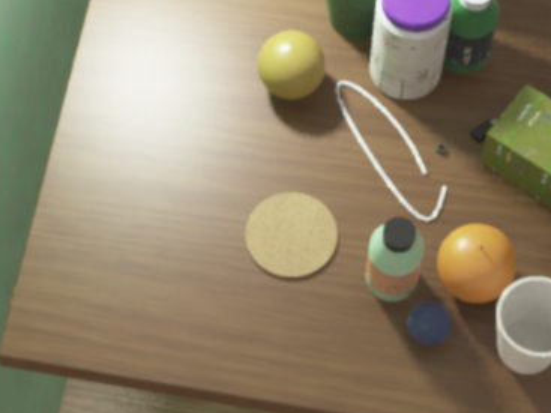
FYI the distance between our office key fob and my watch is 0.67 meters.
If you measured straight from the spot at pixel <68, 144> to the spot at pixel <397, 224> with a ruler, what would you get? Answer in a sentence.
I'd say 0.36 meters.

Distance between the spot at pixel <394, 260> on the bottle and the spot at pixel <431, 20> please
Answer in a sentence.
The distance is about 0.23 meters.

